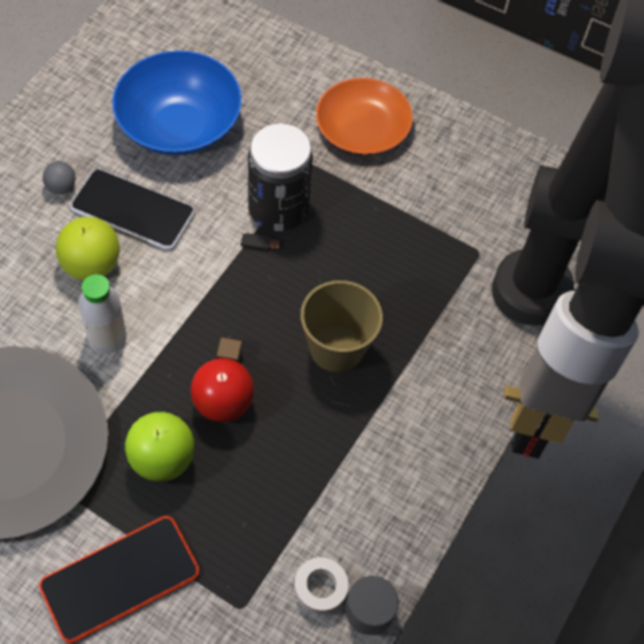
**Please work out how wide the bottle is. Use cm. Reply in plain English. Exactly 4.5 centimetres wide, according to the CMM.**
I'll go with the given 4.5 centimetres.

